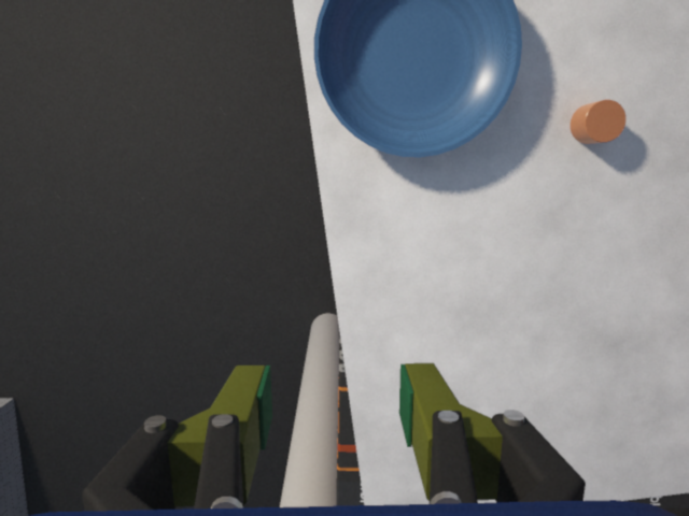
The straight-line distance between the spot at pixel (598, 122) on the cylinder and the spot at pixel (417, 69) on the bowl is 127 mm.
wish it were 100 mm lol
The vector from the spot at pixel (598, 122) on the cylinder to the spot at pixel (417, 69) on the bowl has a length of 127 mm.
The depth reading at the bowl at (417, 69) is 324 mm.
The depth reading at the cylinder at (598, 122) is 315 mm.
